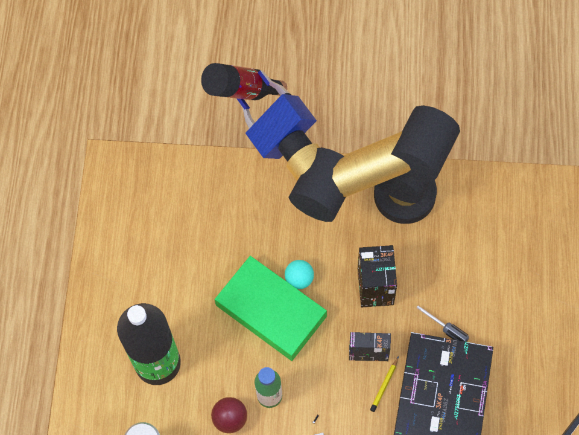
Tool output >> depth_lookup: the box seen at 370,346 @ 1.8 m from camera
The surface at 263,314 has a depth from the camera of 1.9 m.
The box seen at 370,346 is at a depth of 1.8 m.
